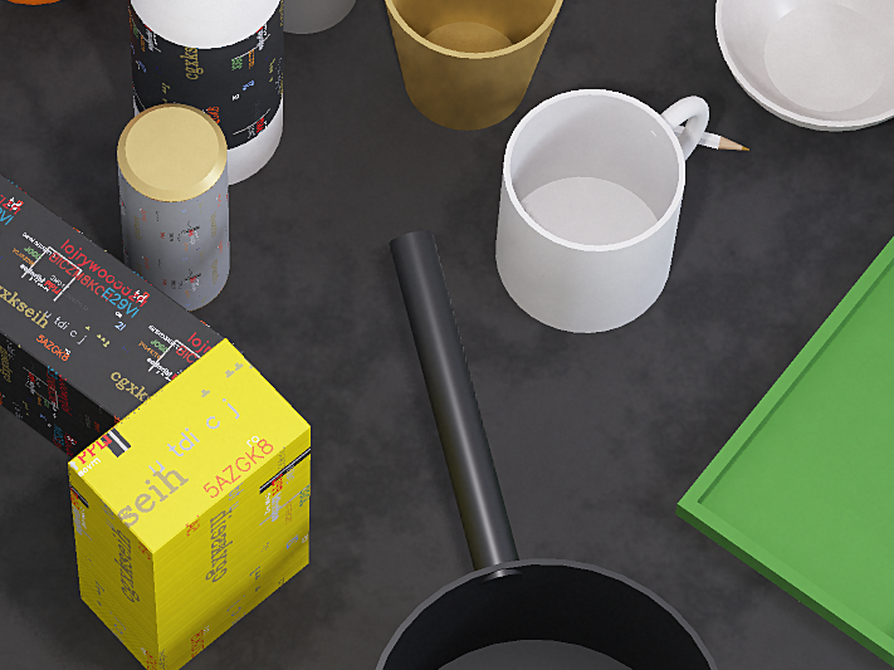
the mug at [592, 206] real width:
0.3 feet
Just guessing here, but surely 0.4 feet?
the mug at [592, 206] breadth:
0.3 feet
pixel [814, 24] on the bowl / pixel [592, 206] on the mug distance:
0.5 feet
